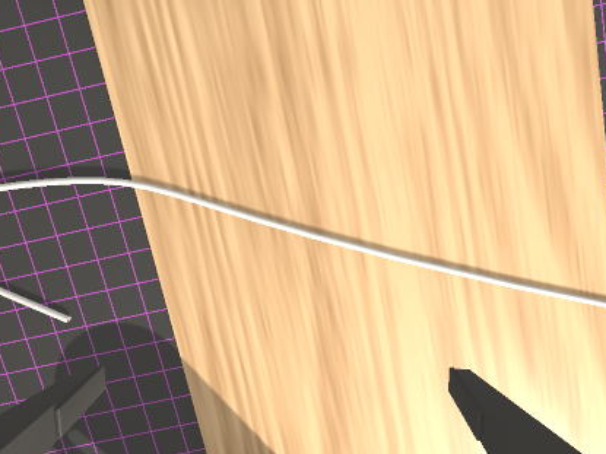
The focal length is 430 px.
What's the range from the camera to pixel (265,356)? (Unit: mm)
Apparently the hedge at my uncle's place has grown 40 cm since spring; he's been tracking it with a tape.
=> 234 mm
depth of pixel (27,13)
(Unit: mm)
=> 207 mm
